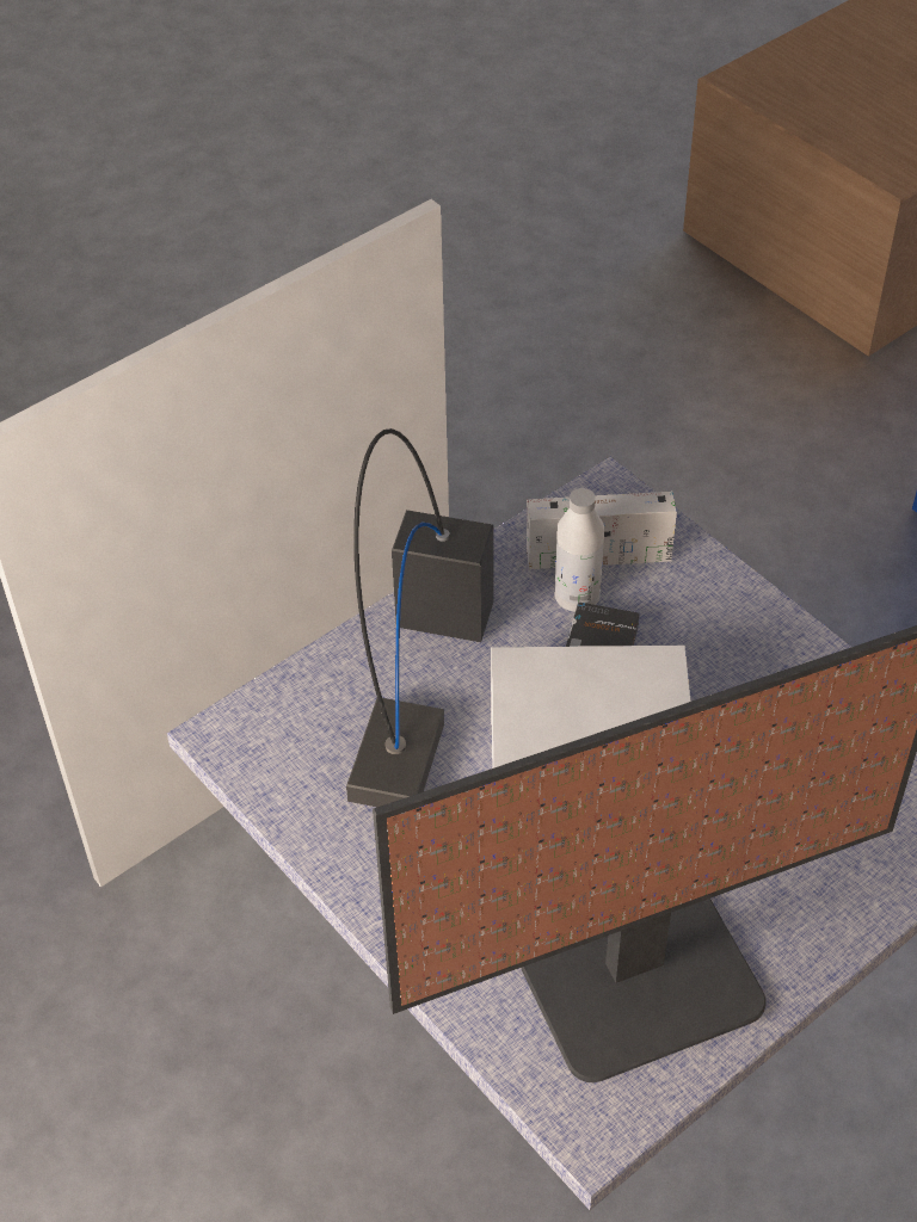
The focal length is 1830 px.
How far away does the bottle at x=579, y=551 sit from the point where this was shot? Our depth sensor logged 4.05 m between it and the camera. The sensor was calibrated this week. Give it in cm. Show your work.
Depth = 405.0 cm (given)
Answer: 405.0 cm
